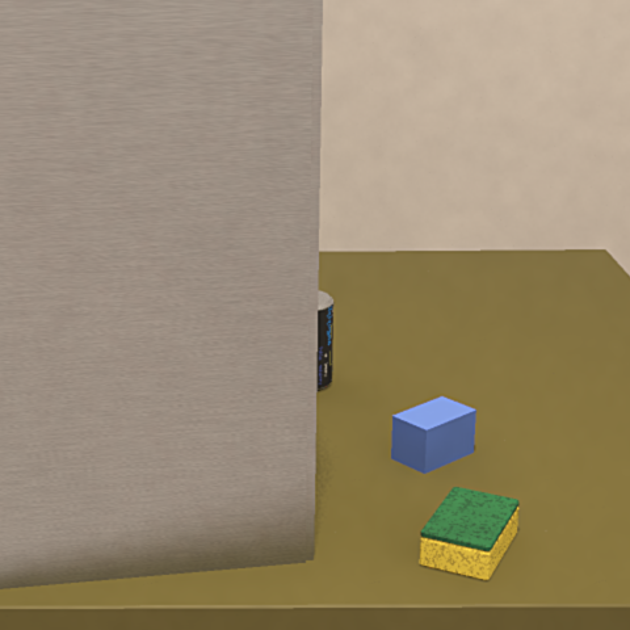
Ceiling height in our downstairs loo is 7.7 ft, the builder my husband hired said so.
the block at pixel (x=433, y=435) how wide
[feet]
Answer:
0.2 ft
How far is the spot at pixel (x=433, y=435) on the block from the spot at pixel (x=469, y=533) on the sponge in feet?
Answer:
0.6 ft
